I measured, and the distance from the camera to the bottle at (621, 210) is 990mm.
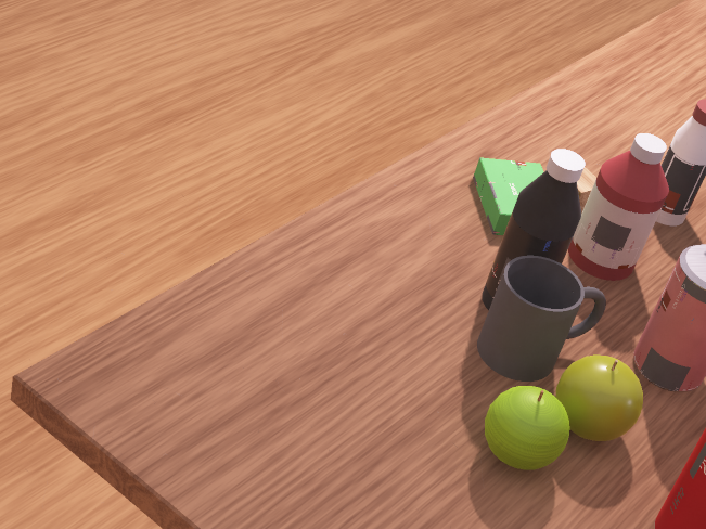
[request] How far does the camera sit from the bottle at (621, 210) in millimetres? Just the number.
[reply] 990
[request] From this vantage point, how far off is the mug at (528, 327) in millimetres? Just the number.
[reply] 895
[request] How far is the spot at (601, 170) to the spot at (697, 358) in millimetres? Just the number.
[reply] 156
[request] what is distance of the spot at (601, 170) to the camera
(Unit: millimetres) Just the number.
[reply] 1000
